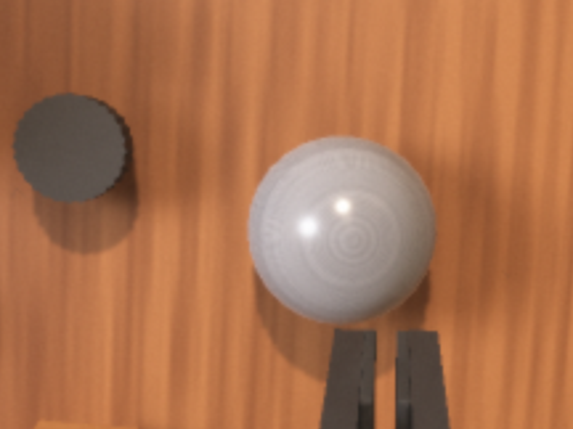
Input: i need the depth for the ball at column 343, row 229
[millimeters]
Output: around 224 millimetres
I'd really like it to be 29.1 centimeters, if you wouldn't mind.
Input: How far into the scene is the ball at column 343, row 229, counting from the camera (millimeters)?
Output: around 224 millimetres
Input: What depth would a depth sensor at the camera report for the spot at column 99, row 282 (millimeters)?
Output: around 265 millimetres
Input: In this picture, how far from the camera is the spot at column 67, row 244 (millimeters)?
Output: around 264 millimetres
